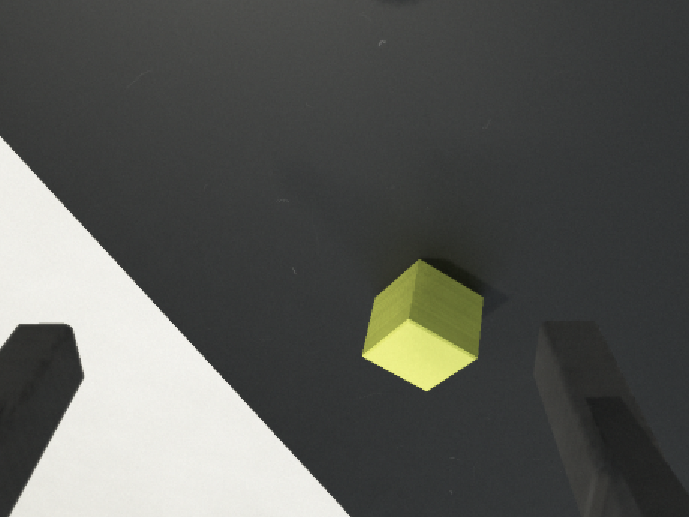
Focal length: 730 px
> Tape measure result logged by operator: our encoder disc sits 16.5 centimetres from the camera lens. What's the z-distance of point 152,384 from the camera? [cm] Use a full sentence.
Point 152,384 sits 37.8 centimetres from the camera.
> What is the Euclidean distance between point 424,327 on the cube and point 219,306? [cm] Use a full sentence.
The segment joining point 424,327 on the cube and point 219,306 has a length of 10.5 centimetres.
